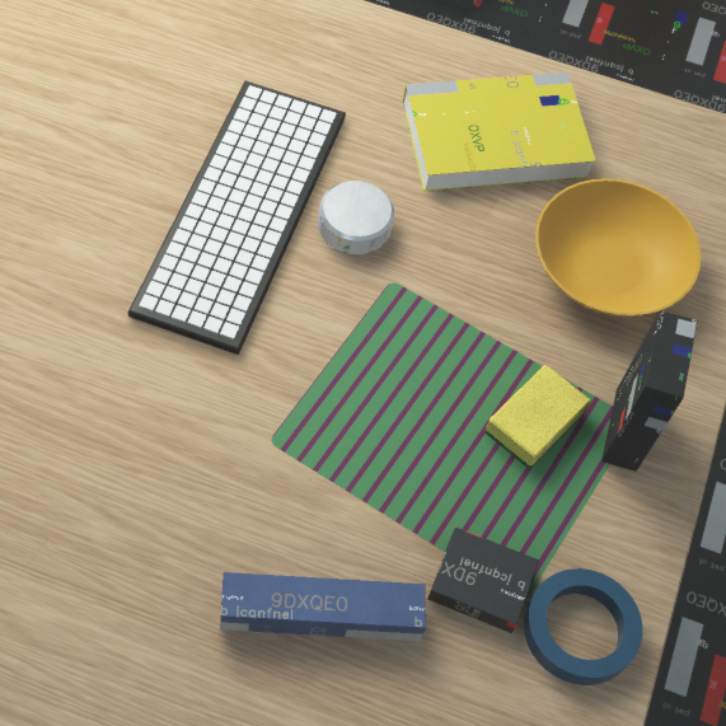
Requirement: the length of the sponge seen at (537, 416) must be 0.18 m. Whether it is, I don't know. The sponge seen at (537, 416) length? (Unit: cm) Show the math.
Distance from the camera ≈ 147.7 cm
Edge pixels: (505, 448), (569, 384)
Size in pixels = sqrt((569 - 505)^2 + (448 - 384)^2) = 91 px
Focal length ≈ 1400 px
Physical size = distance from the camera * size in pixels / focal length = 147.7 * 91 / 1400 = 9.6 cm
